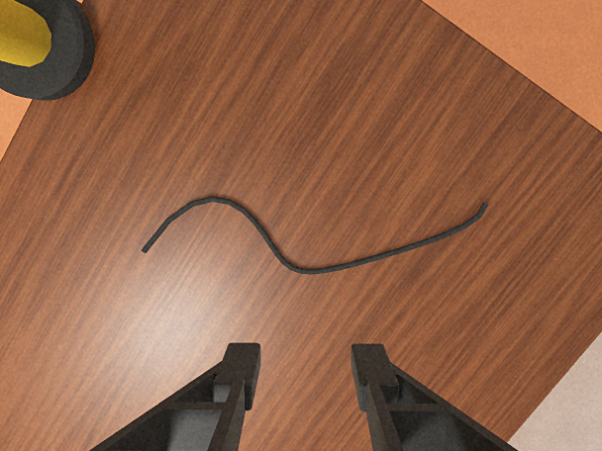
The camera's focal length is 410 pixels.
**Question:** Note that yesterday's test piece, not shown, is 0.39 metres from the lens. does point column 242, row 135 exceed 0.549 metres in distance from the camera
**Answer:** No

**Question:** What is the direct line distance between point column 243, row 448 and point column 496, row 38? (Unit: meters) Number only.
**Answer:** 1.094

